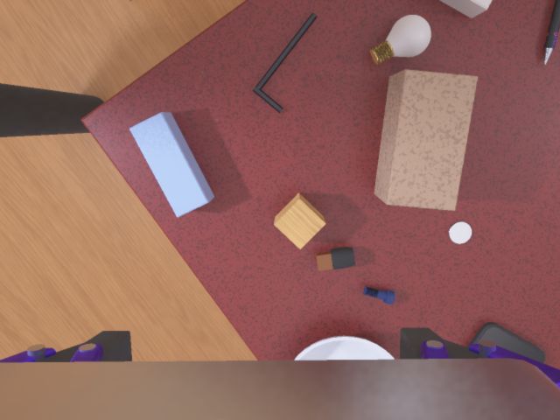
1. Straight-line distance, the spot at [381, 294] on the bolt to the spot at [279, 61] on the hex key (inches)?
8.7 inches.
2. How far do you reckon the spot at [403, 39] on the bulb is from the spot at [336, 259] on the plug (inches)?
7.3 inches.
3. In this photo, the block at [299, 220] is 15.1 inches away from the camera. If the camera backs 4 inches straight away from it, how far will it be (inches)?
19.1 inches.
